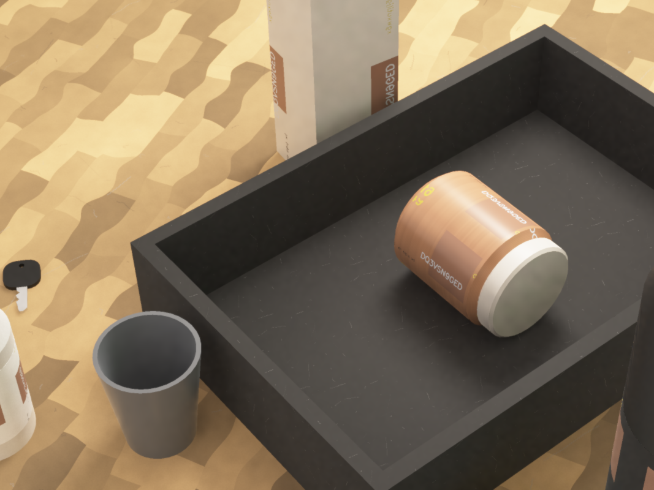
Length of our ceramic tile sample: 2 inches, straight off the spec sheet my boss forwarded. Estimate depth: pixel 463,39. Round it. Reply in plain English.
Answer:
It's roughly 47 inches from the lens.
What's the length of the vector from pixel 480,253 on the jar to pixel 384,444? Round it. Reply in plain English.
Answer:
Just about 5 inches.
